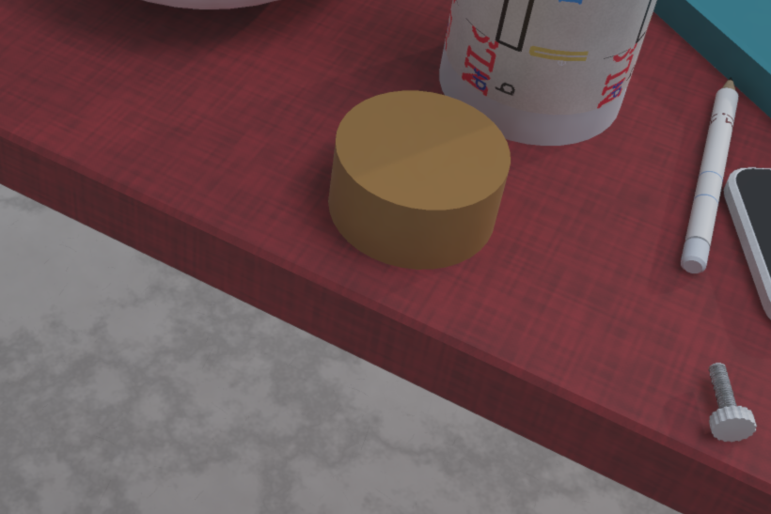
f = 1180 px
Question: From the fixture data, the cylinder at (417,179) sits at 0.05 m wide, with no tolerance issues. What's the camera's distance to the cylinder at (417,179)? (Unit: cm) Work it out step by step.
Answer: True span ≈ 5.0 cm (from the question)
Endpoints: (333, 159), (500, 201)
Span in the image = √((500 − 333)² + (201 − 159)²) = 172 px
Distance = focal length × true span / span in the image = 1180 × 5.0 / 172 = 34.3 cm
